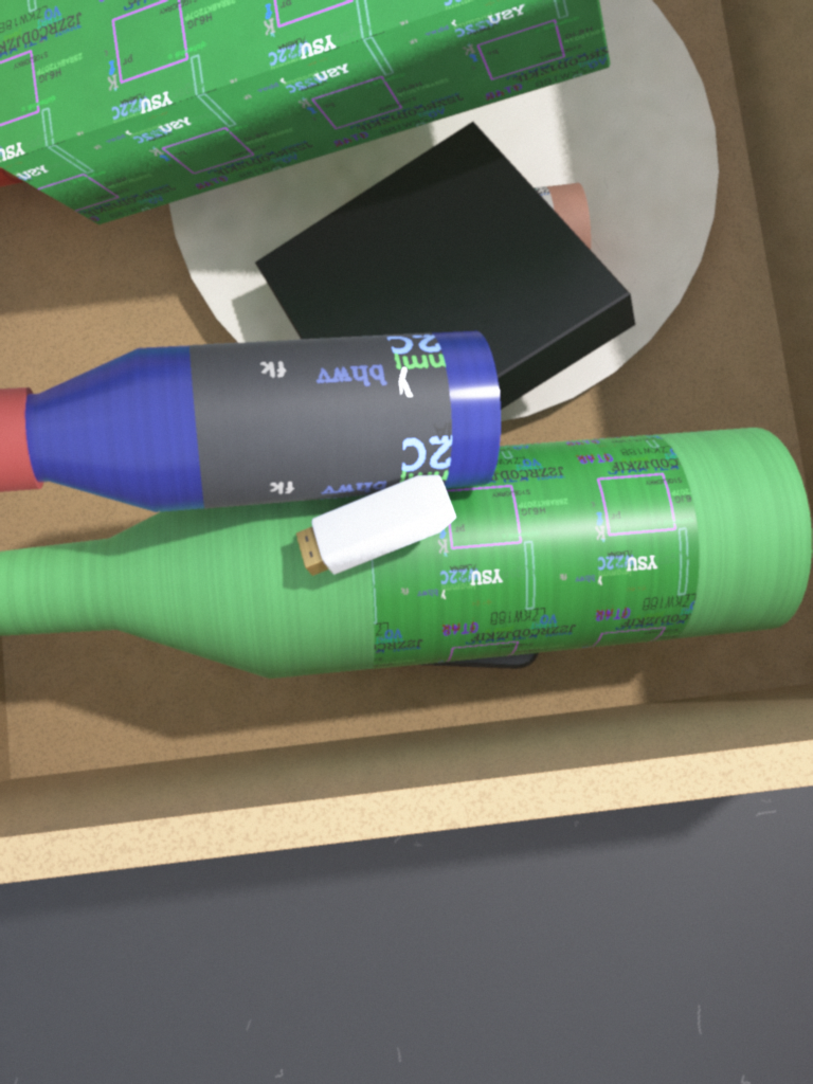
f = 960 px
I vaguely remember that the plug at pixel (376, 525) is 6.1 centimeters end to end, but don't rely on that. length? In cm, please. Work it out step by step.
Distance ≈ 28.8 cm
Edges: (301, 555), (447, 496)
Span in pixels = √((447 − 301)² + (555 − 496)²) = 157 px
Actual span = distance × span in pixels ÷ focal length = 28.8 × 157 ÷ 960 = 4.7 cm
